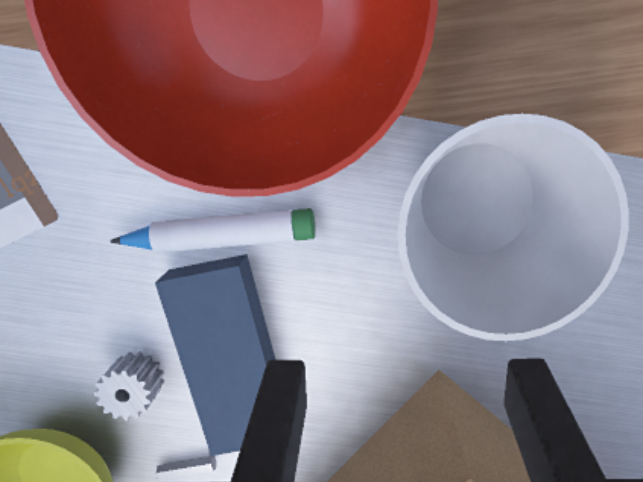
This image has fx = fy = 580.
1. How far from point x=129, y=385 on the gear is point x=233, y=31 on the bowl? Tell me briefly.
Around 18 cm, point to point.
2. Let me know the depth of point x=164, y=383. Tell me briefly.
Depth: 32.5 cm.
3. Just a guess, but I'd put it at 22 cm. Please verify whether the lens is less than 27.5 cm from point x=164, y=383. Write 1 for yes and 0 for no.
0
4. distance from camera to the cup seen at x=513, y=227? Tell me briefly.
28.7 cm from the camera.
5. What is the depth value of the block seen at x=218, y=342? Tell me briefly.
Looks like 29.3 cm.
